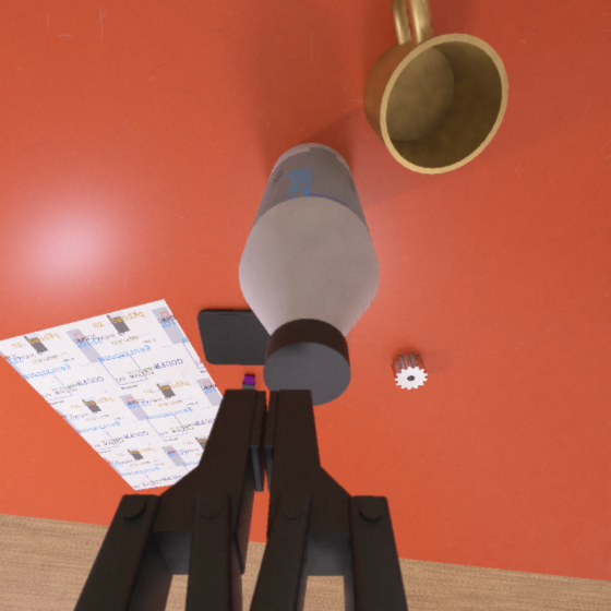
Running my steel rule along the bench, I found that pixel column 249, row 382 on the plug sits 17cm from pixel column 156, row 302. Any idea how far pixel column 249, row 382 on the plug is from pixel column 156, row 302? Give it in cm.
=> No need to estimate: it's 17cm.
